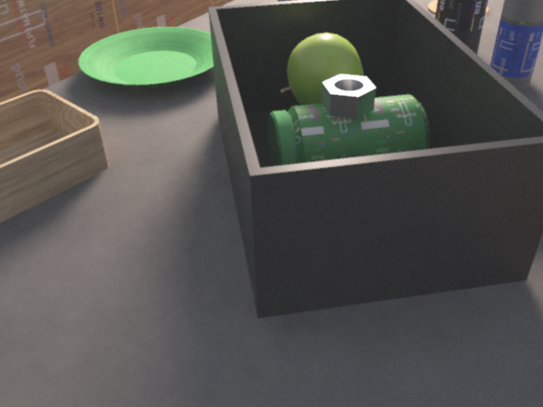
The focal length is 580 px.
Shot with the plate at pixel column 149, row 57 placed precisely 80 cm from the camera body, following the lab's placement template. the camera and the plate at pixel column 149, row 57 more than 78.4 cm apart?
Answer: yes
